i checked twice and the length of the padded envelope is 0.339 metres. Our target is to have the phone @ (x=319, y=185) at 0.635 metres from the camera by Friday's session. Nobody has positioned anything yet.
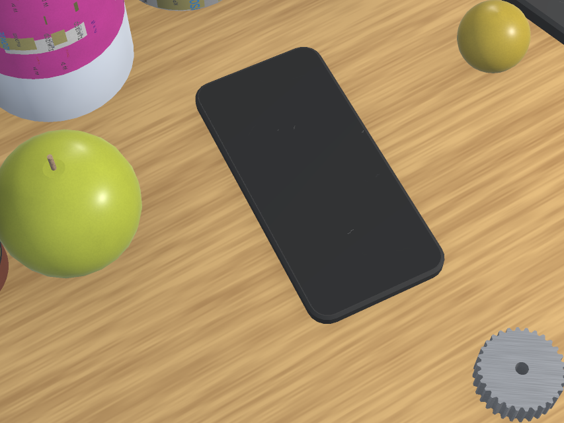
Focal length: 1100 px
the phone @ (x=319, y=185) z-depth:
0.573 metres
